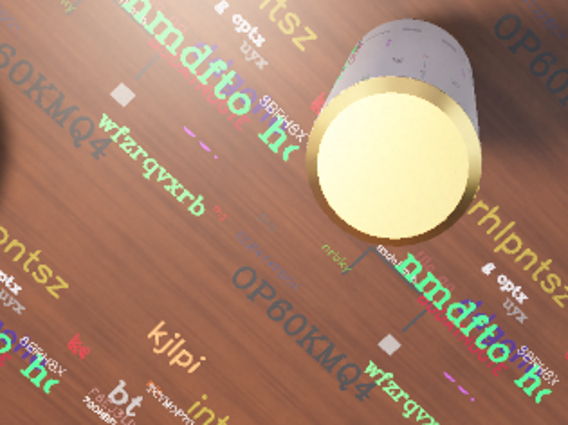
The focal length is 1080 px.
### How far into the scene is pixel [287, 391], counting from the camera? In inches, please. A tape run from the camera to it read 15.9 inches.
15.9 inches.

